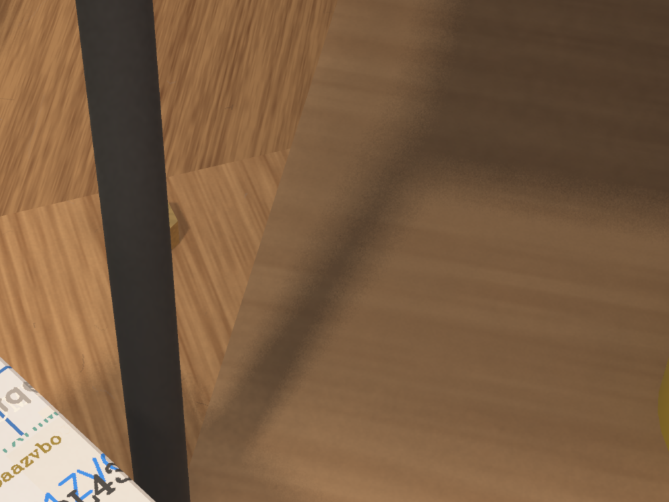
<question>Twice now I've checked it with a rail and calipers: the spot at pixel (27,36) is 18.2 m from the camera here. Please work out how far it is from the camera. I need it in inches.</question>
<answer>I think there's been a mix-up: it looks like 18.2 in, not 18.2 m.</answer>
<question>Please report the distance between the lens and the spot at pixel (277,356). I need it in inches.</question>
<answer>Close to 14.9 in.</answer>
